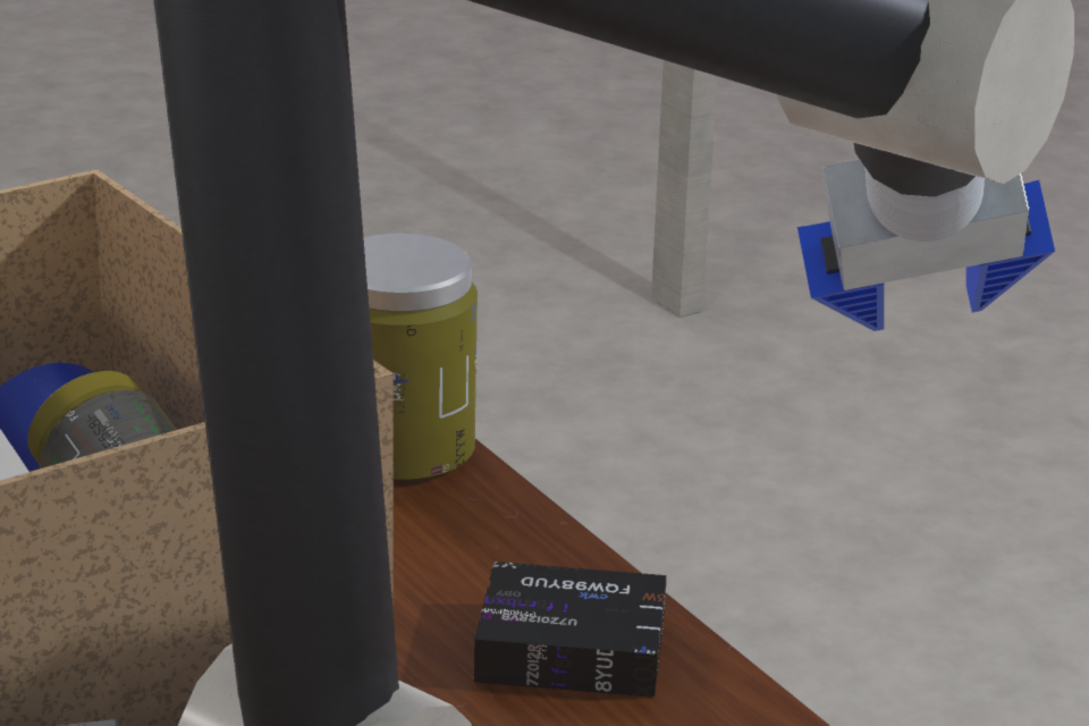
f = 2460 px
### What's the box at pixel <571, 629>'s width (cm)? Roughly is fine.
9 centimeters wide.

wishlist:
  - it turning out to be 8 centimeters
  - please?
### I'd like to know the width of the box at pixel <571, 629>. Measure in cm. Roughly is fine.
That'd be about 9 centimeters.

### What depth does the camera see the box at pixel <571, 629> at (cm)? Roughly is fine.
121 centimeters from the camera.

